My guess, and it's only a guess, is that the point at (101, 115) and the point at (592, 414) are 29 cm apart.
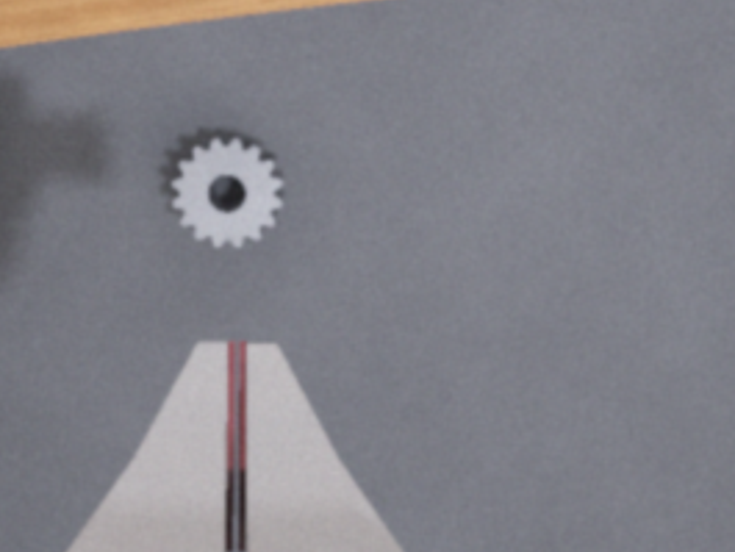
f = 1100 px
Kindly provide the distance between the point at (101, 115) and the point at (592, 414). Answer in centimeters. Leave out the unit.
22.7

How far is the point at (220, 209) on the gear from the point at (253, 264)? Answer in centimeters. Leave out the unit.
3.3

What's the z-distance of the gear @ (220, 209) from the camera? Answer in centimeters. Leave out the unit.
39.5

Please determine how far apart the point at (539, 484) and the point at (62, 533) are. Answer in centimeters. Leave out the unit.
19.8

